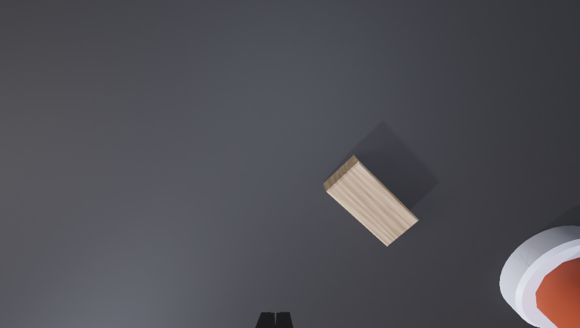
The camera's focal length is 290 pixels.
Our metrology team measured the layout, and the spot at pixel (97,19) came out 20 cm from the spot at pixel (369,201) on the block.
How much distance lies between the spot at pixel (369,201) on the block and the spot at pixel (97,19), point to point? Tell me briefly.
20 cm, as you mentioned.
